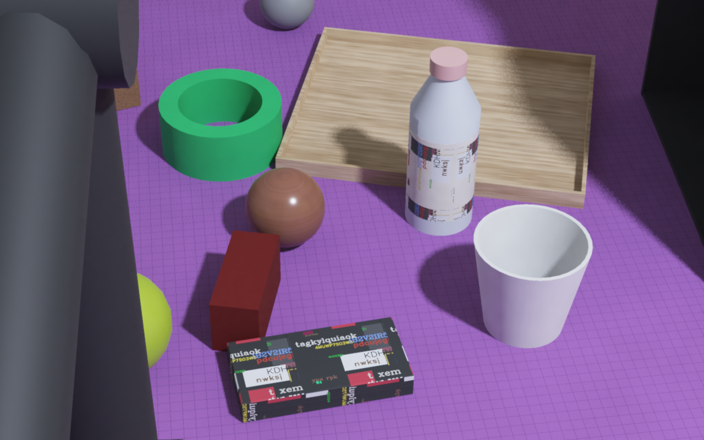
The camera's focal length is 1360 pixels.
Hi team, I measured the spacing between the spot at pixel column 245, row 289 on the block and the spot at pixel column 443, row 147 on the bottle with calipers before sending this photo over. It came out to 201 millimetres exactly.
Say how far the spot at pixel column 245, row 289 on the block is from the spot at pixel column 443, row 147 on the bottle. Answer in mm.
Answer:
201
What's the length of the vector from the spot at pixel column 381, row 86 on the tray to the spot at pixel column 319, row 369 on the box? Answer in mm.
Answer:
407
